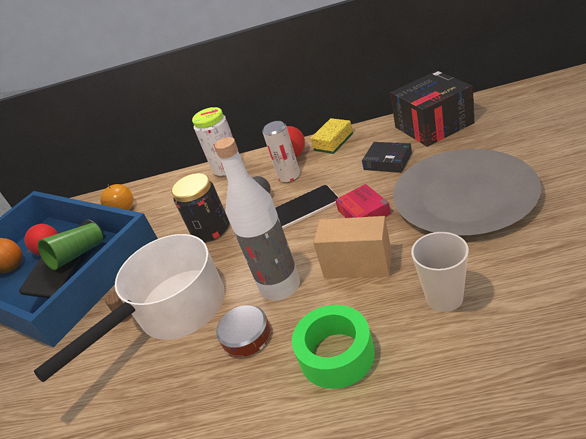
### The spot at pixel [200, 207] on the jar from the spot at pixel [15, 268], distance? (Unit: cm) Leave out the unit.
48.3

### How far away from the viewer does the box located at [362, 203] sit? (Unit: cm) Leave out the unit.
99.5

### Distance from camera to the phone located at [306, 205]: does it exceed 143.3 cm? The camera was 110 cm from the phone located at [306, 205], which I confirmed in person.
No.

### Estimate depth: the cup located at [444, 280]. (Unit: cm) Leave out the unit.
75.4

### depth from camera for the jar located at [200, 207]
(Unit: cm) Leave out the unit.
104.3

